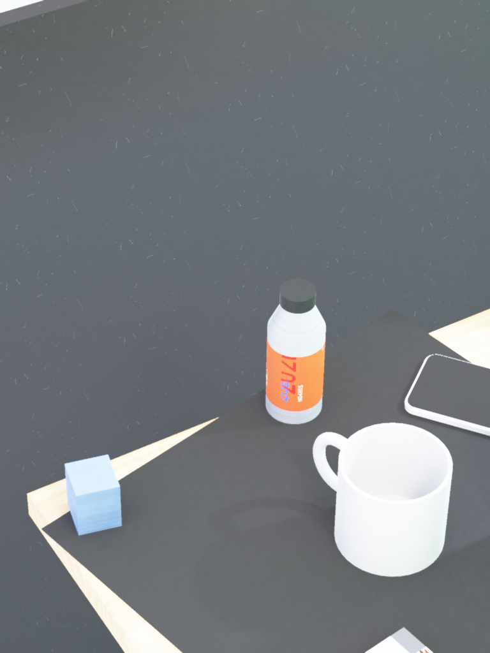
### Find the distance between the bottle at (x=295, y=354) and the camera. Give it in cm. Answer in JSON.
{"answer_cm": 163}

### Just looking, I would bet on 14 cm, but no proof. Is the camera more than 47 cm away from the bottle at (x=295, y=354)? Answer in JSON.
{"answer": true}

